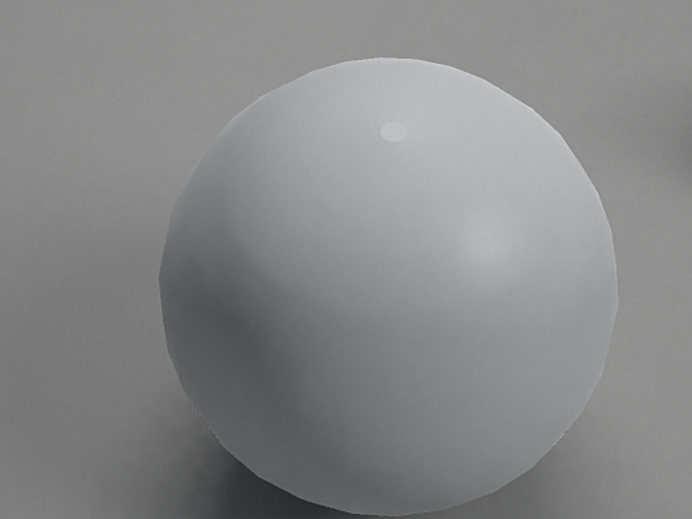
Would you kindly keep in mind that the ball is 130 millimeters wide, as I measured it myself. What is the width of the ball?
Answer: 130 millimeters
